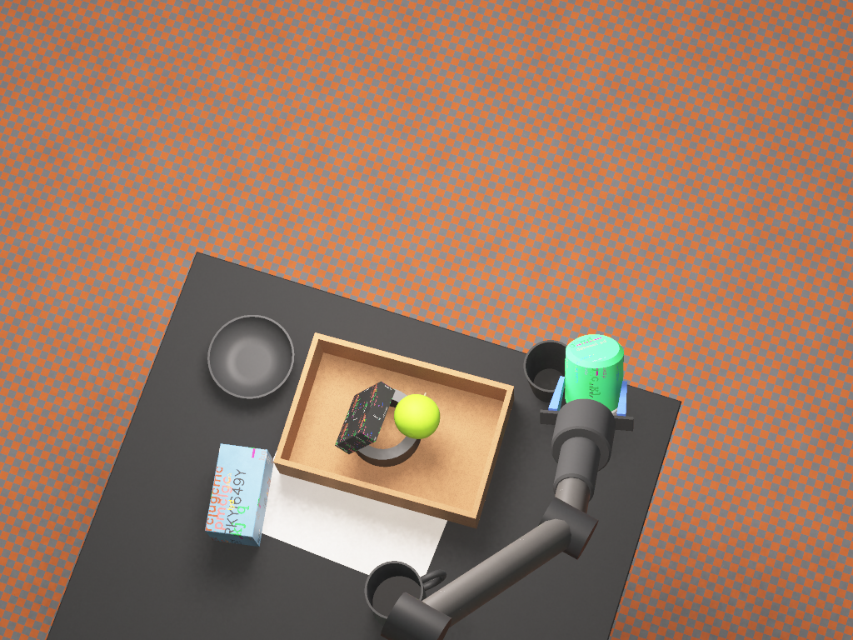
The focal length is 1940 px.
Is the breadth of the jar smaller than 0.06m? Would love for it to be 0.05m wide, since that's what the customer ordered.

Nope

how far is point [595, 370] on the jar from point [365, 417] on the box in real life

Approximately 0.4m

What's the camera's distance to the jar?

Approximately 2.46m

